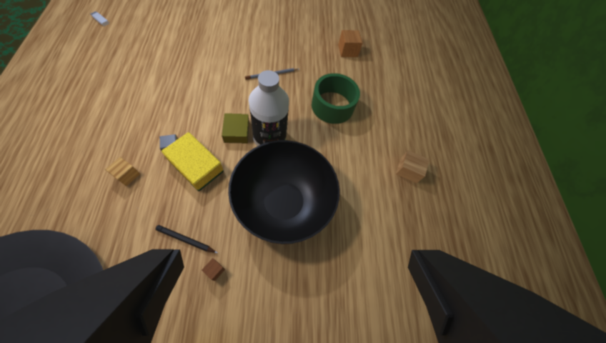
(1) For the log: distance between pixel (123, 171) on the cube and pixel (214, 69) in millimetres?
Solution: Around 283 millimetres.
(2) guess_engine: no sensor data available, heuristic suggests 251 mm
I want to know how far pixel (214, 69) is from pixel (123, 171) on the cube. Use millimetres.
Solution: Around 283 millimetres.
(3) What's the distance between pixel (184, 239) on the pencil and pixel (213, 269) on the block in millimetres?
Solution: Around 72 millimetres.
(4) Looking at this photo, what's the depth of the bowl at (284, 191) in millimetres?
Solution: Around 476 millimetres.
